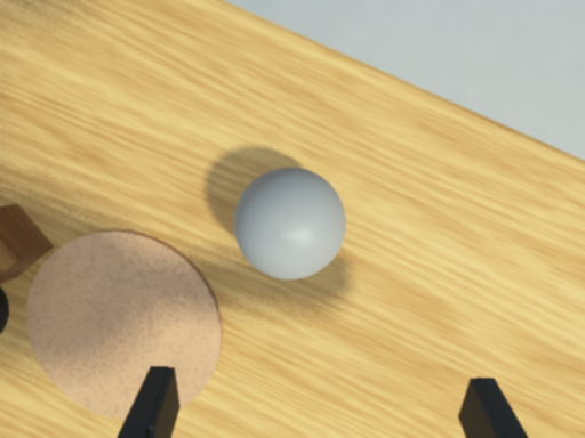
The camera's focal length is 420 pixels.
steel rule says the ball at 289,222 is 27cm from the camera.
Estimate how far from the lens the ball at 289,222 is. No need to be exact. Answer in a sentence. The camera is 27cm from the ball at 289,222.
